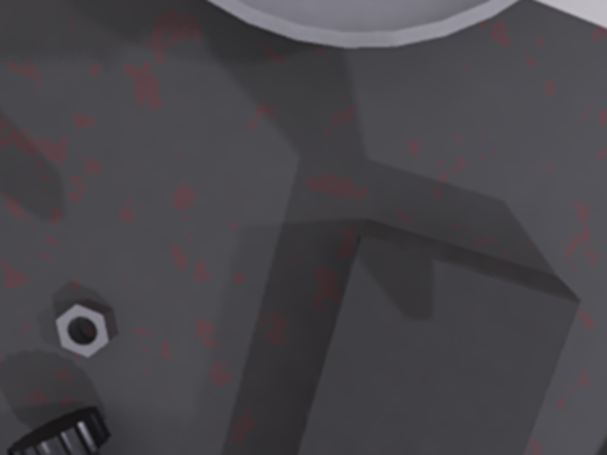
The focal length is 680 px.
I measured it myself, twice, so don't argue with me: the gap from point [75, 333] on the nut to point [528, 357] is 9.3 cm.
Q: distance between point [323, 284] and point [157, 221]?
about 3.6 cm

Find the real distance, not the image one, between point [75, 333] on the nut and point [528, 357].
9.3 cm

